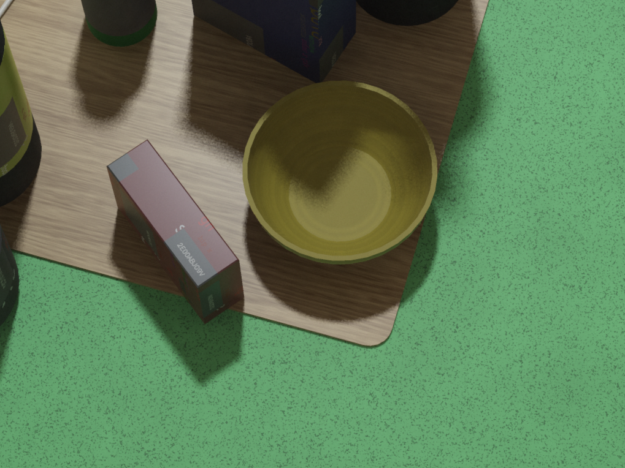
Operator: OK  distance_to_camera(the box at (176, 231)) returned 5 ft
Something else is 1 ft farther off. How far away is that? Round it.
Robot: Going by the figure you gave, it's 6 ft.
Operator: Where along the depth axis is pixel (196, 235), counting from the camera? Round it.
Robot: That's 5 ft.
